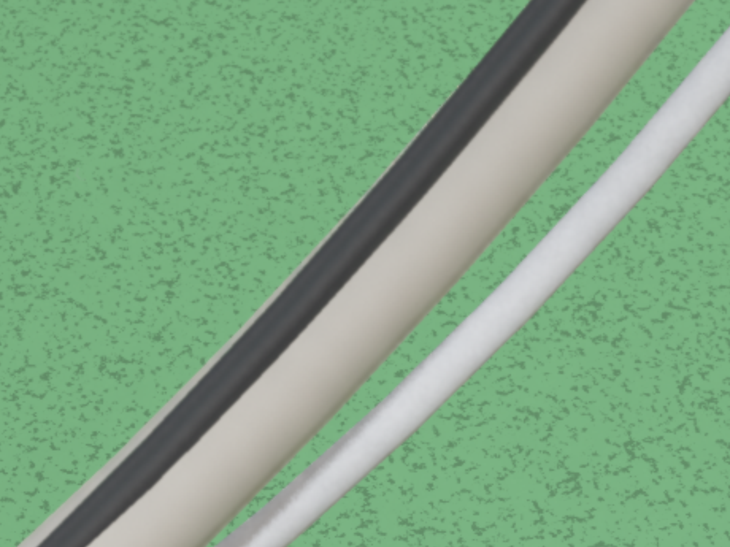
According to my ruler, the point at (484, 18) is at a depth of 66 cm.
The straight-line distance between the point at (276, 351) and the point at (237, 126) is 34 cm.
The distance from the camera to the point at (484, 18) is 66 cm.
